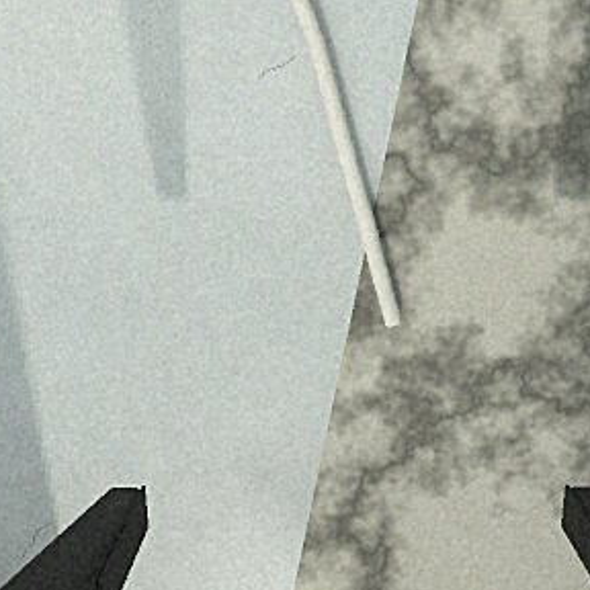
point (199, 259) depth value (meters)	0.15
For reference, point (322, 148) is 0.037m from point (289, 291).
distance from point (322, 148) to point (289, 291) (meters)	0.037
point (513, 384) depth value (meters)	0.155
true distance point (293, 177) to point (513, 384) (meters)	0.079
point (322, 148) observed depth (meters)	0.141
